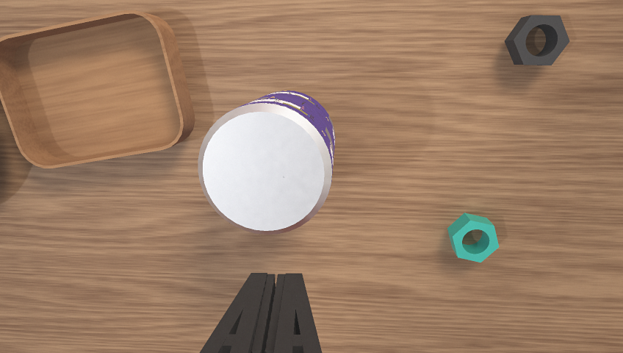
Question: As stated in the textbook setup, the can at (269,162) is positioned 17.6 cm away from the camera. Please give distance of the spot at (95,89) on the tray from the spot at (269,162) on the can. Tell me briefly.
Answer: I get 15.3 cm.

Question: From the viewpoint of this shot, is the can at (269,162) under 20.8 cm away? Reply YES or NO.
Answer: YES

